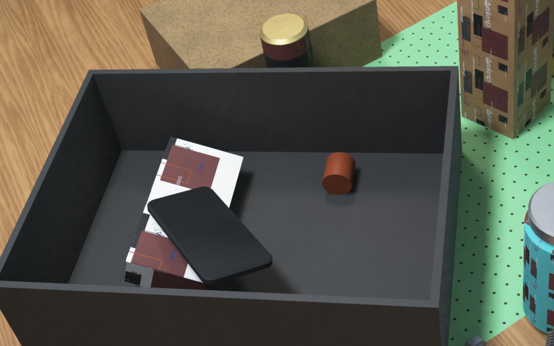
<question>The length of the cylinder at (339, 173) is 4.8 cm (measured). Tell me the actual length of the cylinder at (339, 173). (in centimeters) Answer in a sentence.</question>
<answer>Along its longest axis, the cylinder at (339, 173) measures 4.8 cm.</answer>
